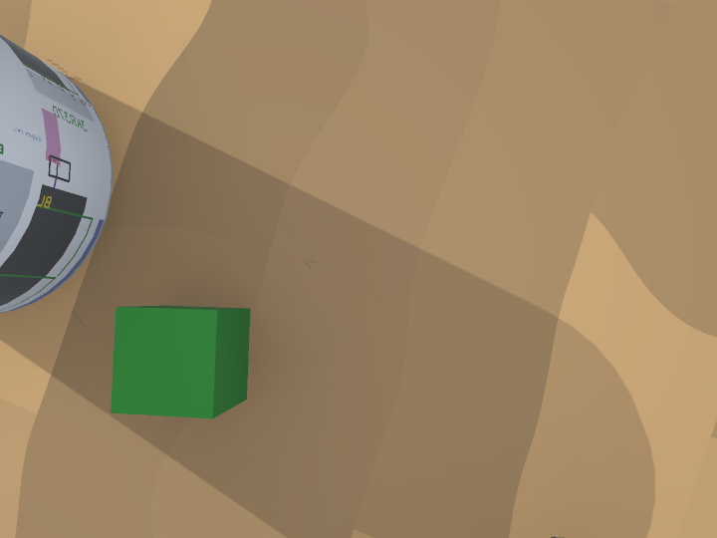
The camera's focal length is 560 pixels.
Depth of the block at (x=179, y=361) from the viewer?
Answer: About 5 inches from the camera.
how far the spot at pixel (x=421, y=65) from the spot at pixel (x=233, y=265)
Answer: My estimate is 2.9 inches.
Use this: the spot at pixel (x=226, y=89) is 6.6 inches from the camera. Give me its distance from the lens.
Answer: Depth: 6.6 inches.
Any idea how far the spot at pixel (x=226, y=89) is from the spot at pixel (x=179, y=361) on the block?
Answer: It comes to 3.2 inches.
